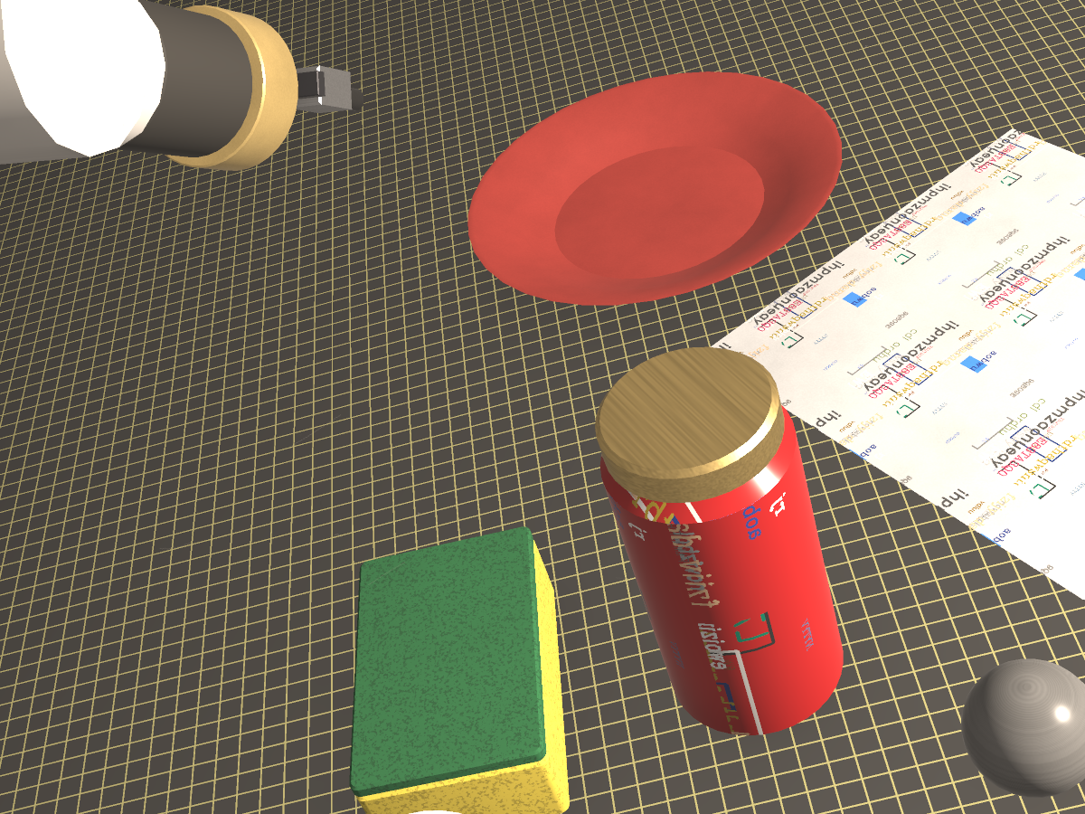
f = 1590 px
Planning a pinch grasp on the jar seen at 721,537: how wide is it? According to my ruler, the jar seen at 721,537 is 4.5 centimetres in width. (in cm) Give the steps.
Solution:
Physical span ≈ 4.5 cm (from the question)
No estimate is needed, so the answer is 4.5 cm.
